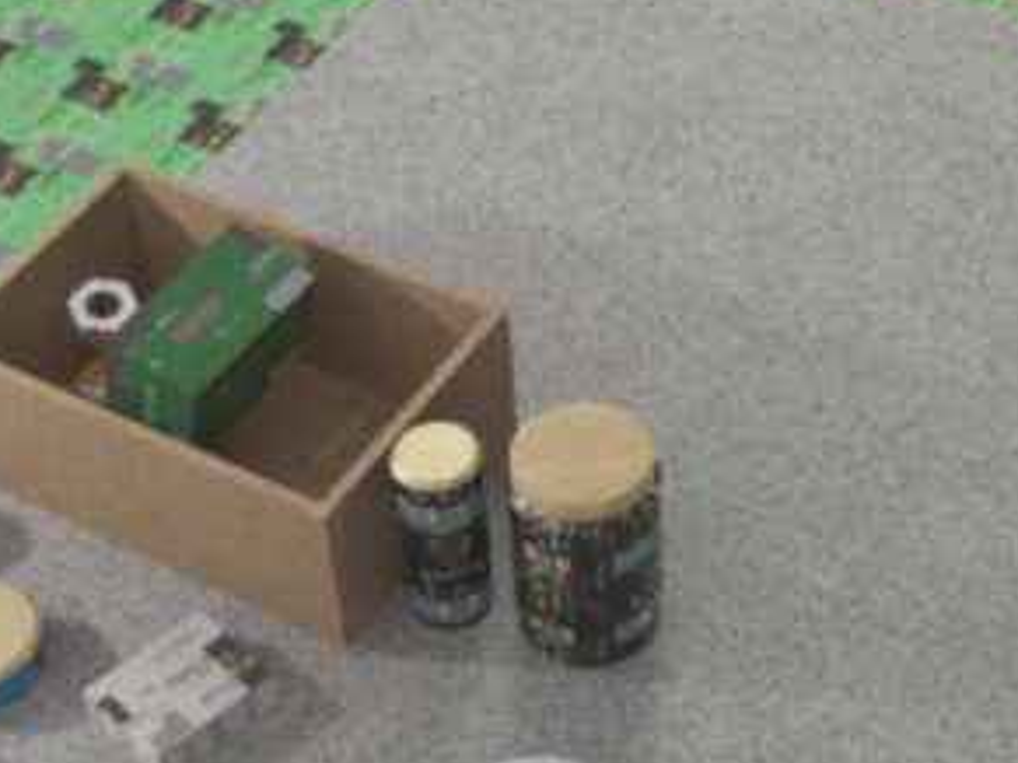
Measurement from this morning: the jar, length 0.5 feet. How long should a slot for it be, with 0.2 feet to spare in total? 0.7 feet
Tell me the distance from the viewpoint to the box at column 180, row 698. 4.3 feet
